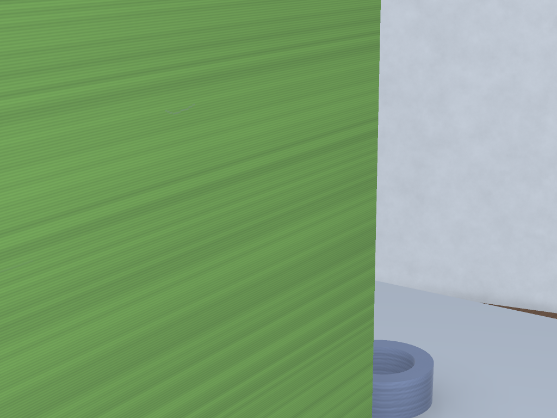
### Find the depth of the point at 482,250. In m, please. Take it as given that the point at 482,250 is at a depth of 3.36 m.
3.36 m

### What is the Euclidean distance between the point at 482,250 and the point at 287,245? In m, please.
3.181 m

